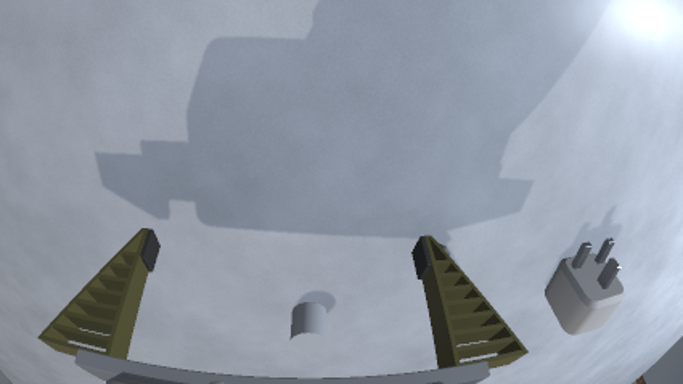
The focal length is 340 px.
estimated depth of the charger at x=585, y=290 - 0.149m.
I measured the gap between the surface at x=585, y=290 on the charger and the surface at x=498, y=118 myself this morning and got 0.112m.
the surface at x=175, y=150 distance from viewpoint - 0.119m.
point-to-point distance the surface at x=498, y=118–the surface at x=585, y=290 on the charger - 0.112m.
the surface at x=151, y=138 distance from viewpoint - 0.115m.
